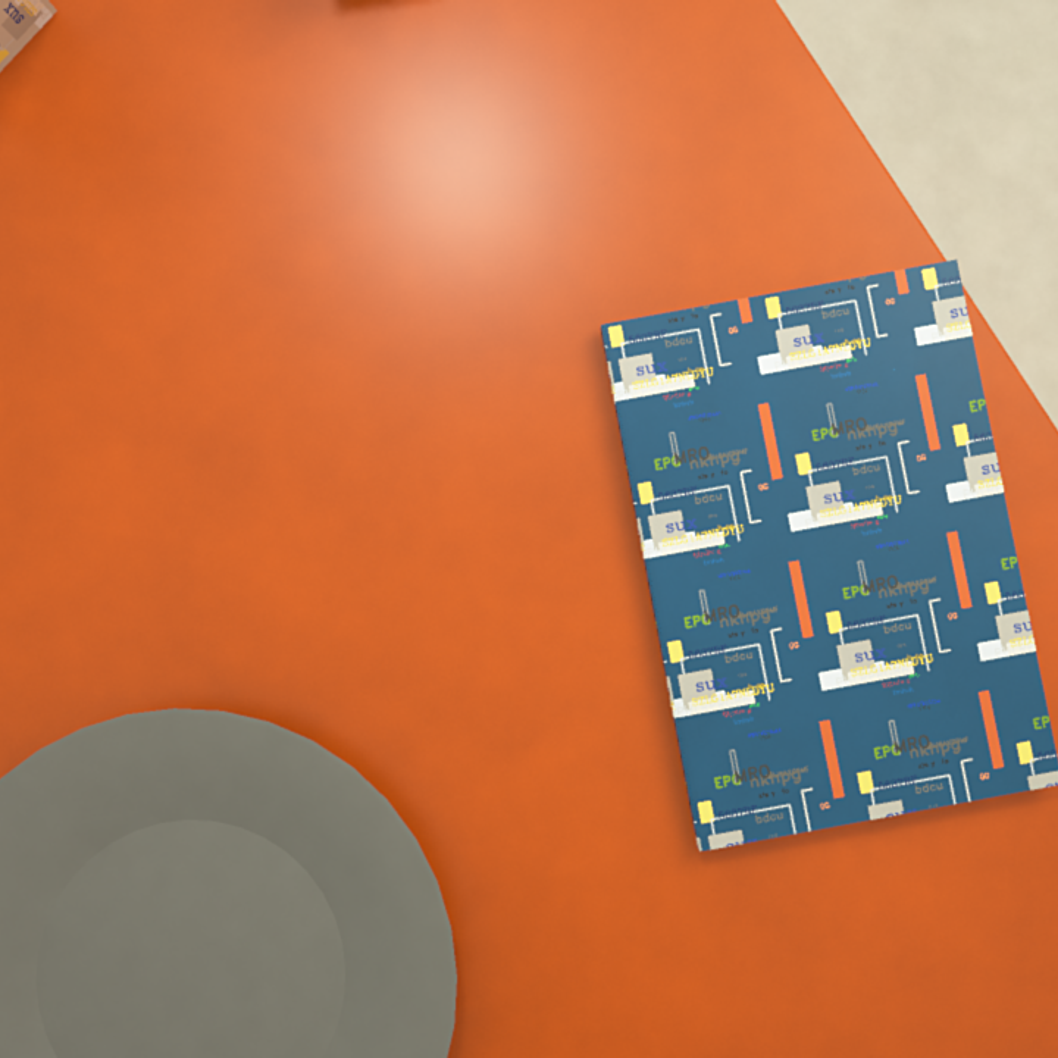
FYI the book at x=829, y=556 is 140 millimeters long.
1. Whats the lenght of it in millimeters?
140 millimeters
